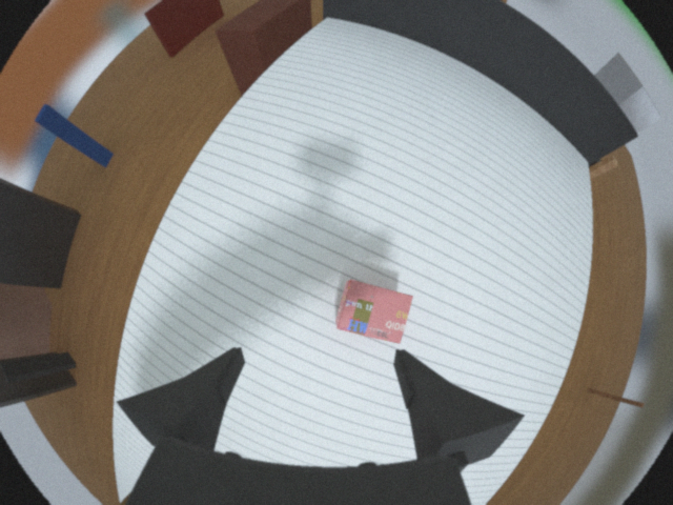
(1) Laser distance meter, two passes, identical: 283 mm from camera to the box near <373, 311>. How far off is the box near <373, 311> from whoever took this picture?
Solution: 283 mm
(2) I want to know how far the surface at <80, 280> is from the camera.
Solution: 1449 mm
